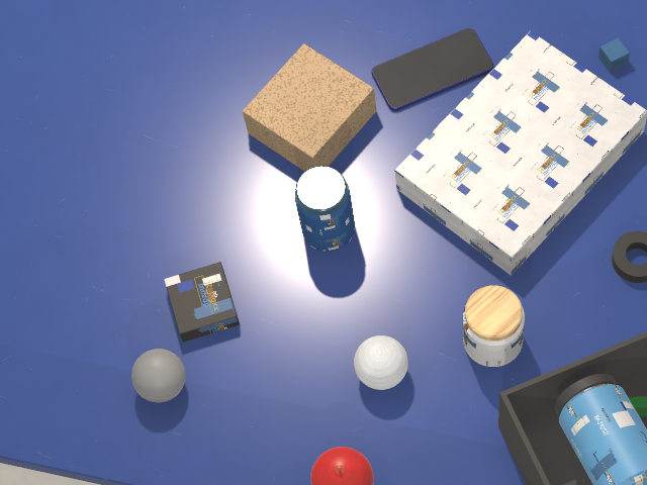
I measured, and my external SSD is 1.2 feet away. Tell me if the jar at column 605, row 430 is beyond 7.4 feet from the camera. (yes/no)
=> No.
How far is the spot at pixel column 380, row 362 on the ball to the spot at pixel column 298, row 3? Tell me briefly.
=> roughly 1.9 feet
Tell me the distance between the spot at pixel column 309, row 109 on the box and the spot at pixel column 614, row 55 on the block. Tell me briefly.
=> They're about 1.4 feet apart.
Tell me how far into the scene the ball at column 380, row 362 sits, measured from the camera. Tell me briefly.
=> Its depth is about 6.2 feet.
